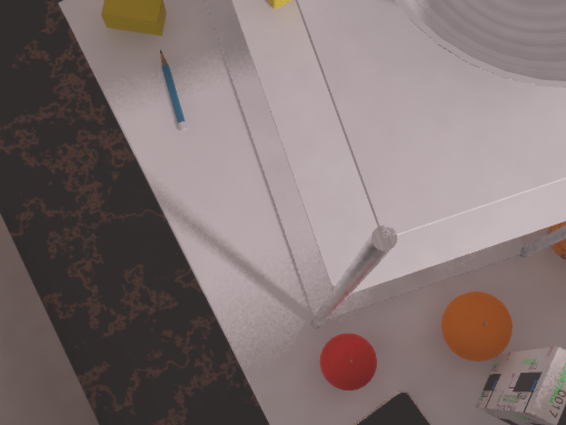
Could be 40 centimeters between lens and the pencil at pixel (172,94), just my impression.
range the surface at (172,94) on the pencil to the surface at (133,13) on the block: 10 centimeters.
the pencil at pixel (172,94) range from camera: 111 centimeters.
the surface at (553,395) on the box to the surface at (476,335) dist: 17 centimeters.
